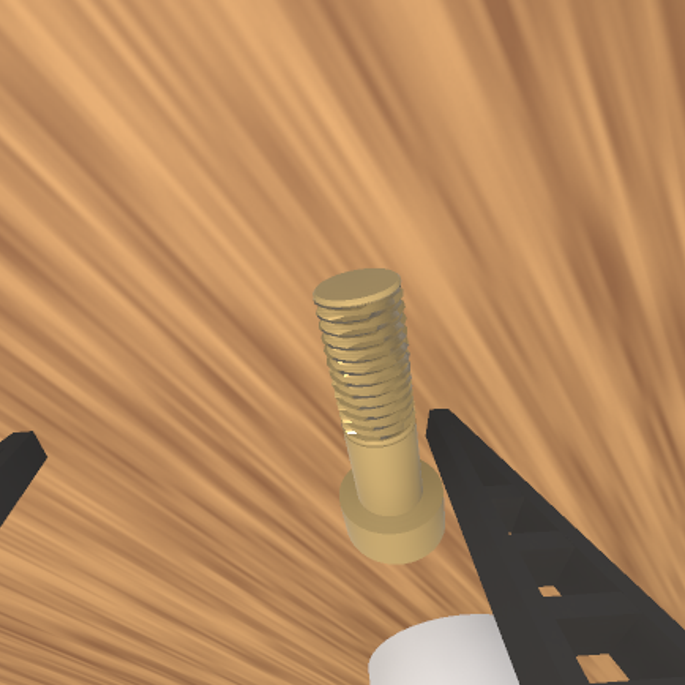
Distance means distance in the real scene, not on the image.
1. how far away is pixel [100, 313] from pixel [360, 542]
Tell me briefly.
Straight line: 7.6 centimeters.
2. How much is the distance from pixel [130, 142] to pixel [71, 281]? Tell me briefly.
I get 2.9 centimeters.
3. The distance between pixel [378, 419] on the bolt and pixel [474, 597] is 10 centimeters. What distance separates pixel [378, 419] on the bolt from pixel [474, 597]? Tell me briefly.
It's 10 centimeters, as stated.
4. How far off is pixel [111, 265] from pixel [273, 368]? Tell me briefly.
Straight line: 3.5 centimeters.
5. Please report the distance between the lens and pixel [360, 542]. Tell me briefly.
The camera is 8.2 centimeters from pixel [360, 542].
